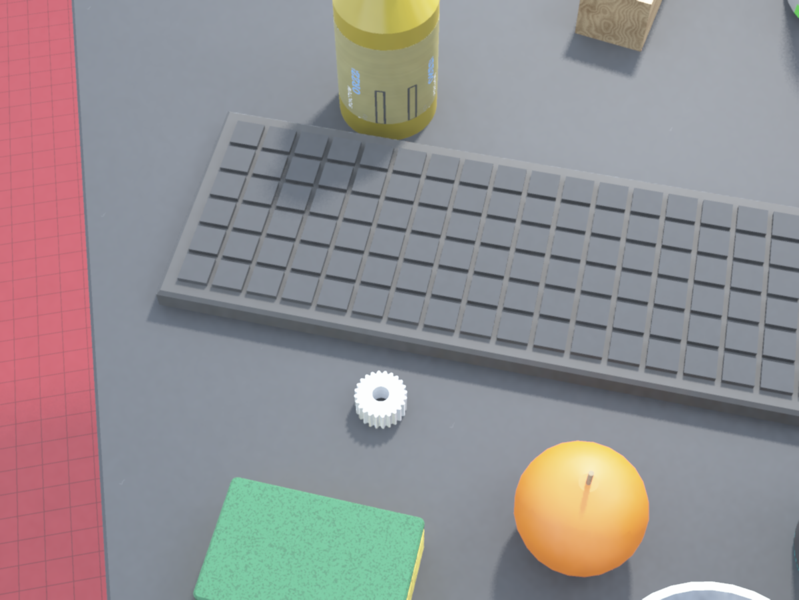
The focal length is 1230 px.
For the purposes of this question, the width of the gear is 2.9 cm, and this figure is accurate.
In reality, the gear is 2.9 cm wide.
